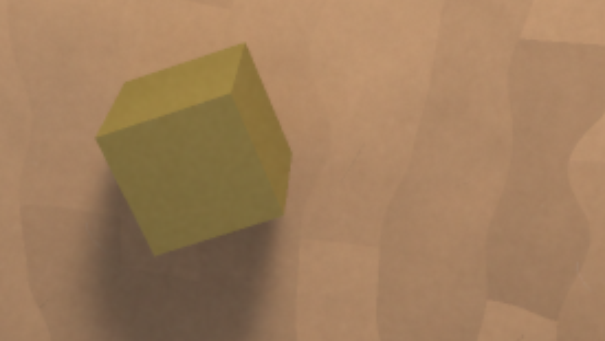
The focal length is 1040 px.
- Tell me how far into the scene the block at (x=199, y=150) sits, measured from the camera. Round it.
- roughly 0.34 meters
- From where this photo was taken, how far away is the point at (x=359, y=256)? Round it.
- roughly 0.41 meters
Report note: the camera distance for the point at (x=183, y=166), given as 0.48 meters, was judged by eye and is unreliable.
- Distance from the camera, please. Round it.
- roughly 0.34 meters
